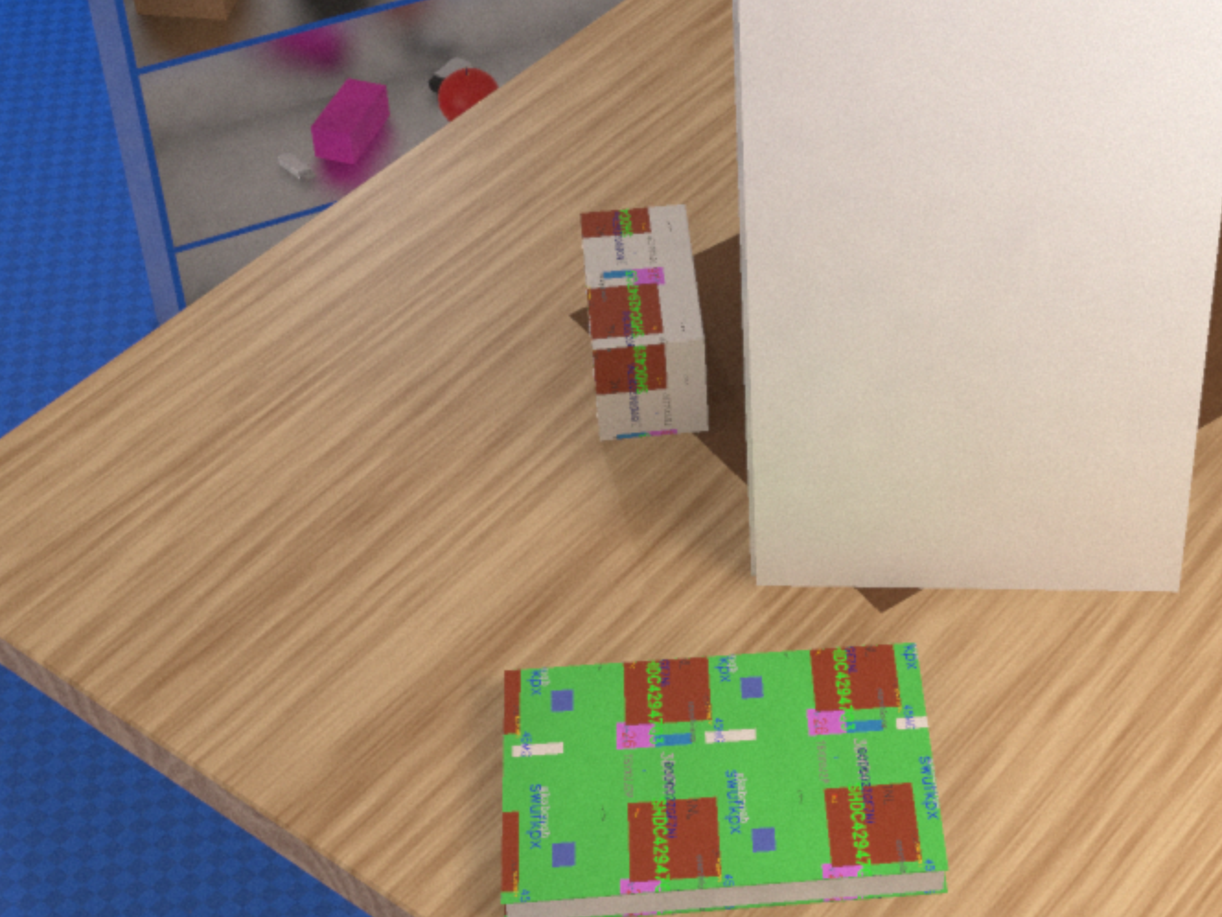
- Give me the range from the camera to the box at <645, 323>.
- about 1.52 m
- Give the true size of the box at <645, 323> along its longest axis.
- about 0.14 m
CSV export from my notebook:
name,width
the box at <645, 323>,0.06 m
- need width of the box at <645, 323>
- 0.06 m
